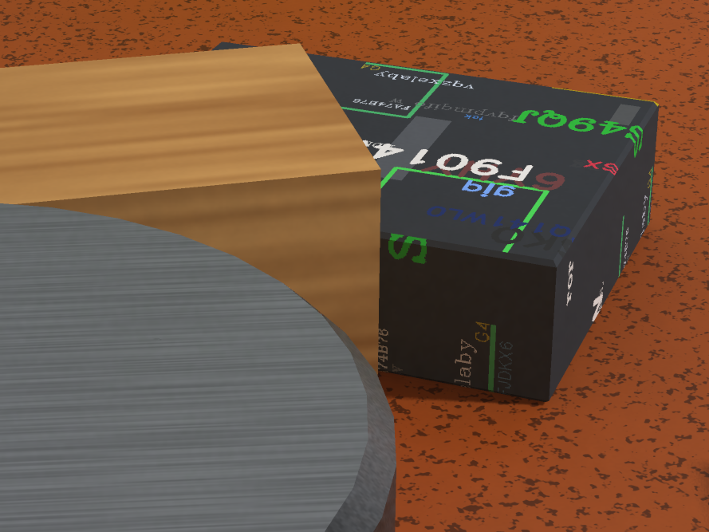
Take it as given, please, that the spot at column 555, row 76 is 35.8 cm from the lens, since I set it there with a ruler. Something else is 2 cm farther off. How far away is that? 37.8 cm
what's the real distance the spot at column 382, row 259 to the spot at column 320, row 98 3.8 cm
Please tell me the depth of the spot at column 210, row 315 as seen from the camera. 12.4 cm
